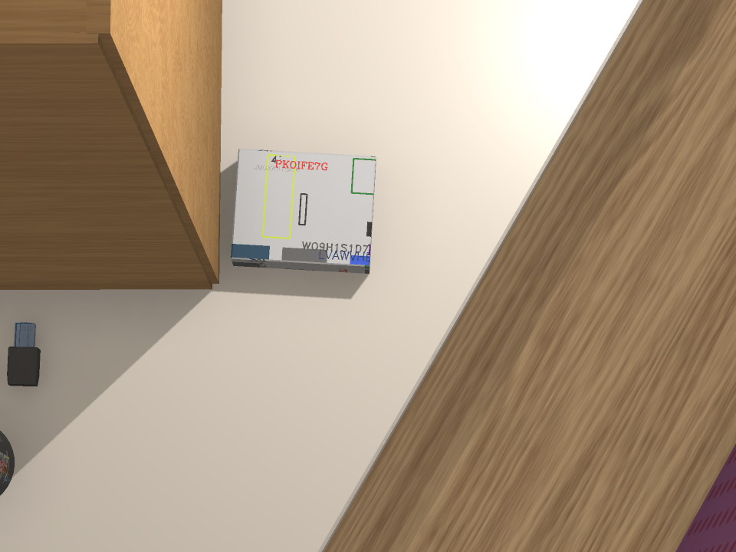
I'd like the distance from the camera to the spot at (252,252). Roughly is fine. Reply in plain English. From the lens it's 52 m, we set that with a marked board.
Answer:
I think there's been a mix-up: it looks like 52 in, not 52 m.
